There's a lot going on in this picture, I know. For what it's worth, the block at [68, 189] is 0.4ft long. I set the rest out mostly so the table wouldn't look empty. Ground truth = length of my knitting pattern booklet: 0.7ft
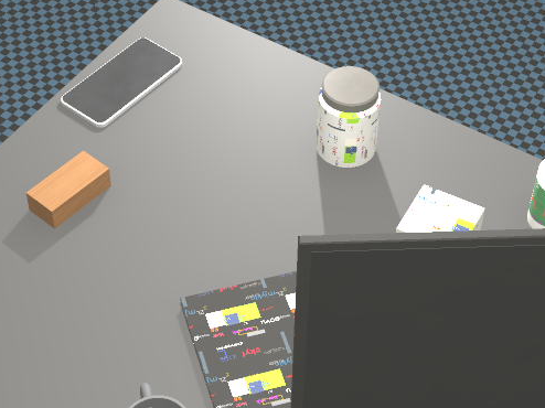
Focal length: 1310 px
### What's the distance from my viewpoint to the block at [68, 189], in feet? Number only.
6.3

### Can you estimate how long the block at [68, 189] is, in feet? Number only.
0.4

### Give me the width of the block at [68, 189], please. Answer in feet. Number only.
0.2

